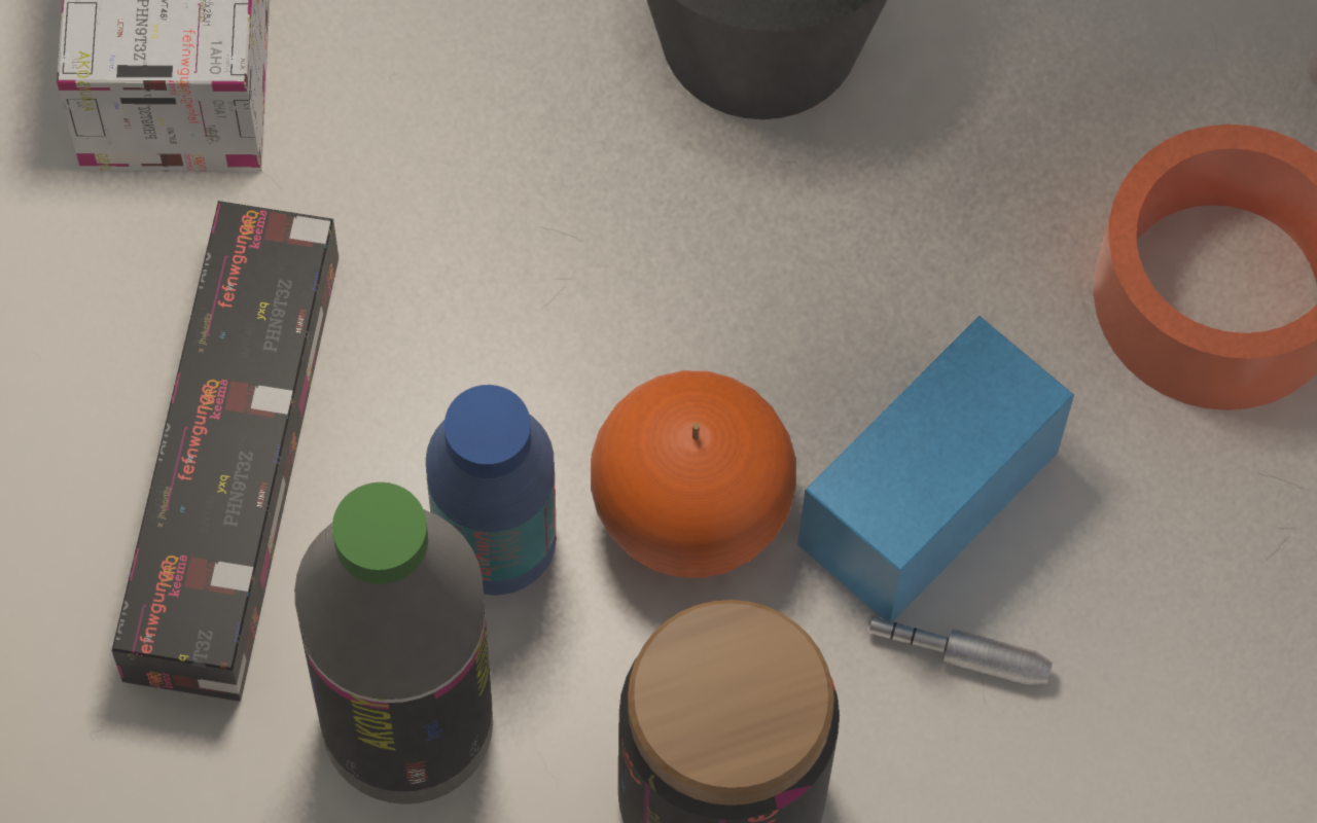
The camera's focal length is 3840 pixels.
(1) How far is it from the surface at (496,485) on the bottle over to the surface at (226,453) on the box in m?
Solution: about 0.12 metres
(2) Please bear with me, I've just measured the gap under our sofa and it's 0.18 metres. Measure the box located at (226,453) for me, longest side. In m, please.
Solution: about 0.19 metres
